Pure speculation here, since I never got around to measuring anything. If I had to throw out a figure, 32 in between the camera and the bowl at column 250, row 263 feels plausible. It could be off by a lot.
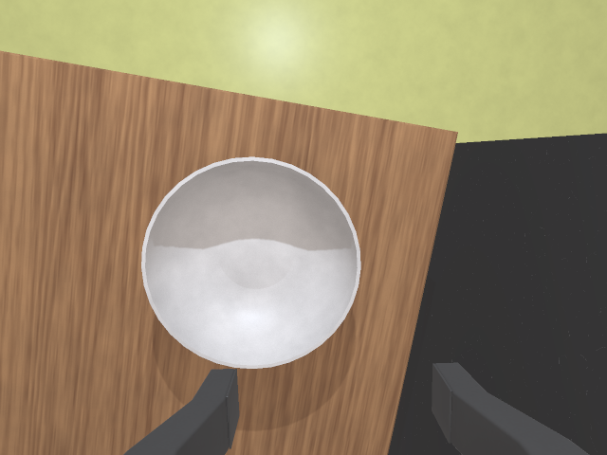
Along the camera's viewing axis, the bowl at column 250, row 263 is 15.7 in out.
